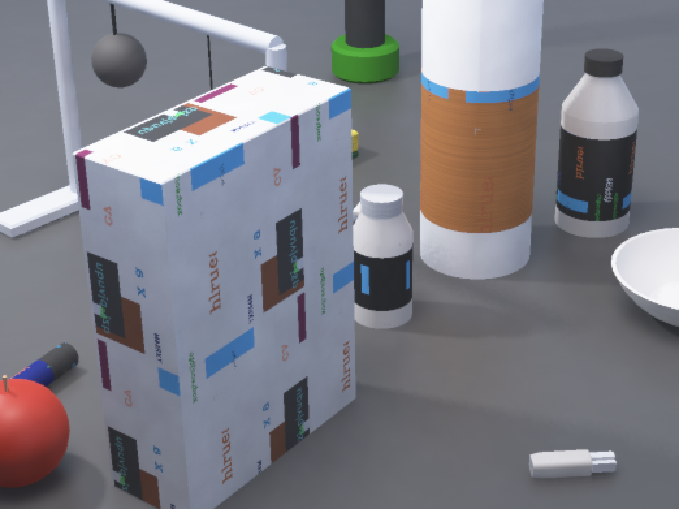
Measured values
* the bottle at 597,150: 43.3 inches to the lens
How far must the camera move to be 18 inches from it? 25.3 inches
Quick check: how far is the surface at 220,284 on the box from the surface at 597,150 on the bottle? 17.3 inches
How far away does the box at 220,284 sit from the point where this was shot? 30.6 inches
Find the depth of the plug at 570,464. 33.4 inches
